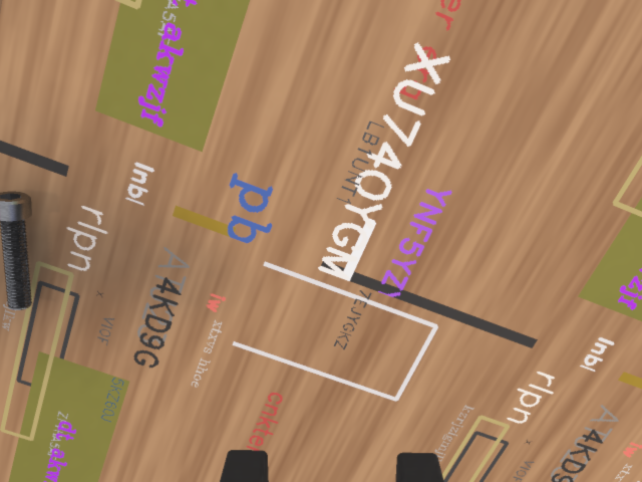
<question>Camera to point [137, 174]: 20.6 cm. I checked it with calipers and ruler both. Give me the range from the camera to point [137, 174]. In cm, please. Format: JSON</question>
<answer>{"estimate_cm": 20.6}</answer>
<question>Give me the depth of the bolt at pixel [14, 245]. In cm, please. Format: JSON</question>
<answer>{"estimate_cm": 20.7}</answer>
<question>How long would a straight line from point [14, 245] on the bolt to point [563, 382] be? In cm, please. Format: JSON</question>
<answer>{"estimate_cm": 22.9}</answer>
